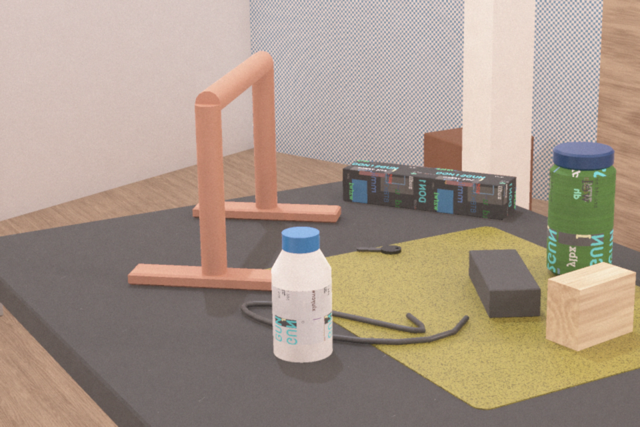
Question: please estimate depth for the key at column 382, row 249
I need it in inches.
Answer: 50.9 in

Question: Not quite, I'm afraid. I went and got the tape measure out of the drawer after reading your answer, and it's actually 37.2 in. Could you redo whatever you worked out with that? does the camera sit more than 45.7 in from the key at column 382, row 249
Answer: nope

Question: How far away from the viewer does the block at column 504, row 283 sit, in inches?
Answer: 32.3 in

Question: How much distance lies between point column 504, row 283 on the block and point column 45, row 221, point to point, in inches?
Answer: 105.9 in

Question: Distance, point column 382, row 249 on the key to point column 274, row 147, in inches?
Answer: 5.3 in

